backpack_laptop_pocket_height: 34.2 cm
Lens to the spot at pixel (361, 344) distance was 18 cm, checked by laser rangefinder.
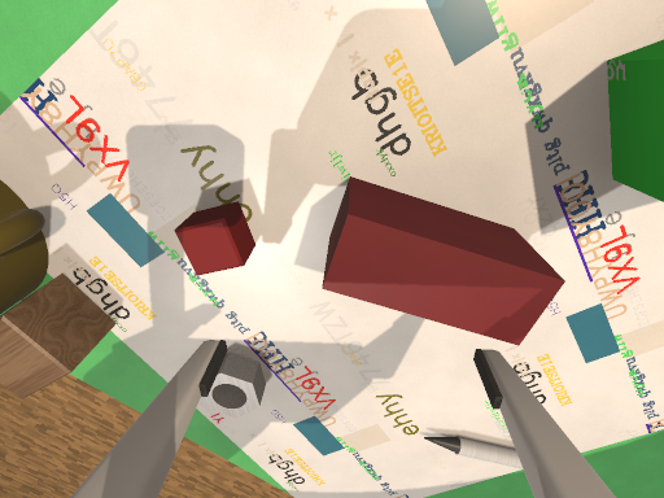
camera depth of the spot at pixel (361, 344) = 18 cm
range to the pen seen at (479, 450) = 19.9 cm
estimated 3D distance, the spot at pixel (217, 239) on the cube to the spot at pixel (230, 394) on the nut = 10 cm
